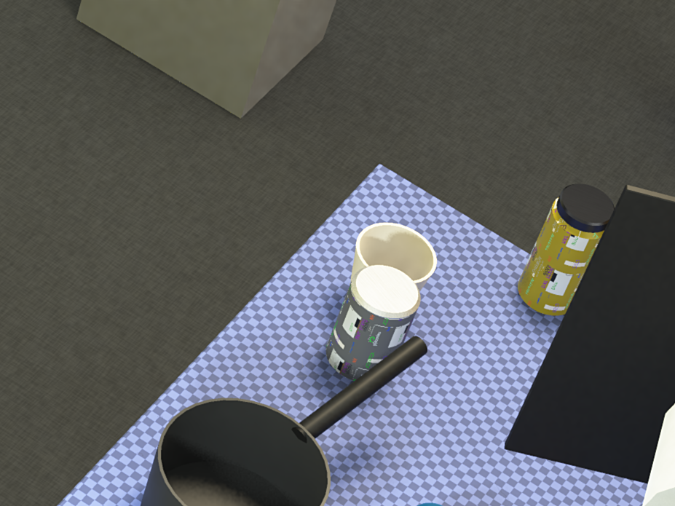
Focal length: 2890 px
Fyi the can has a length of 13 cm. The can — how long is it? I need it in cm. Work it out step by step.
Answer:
Actual size = 13.0 cm (your figure)
There's nothing to calculate: the length is 13.0 cm.
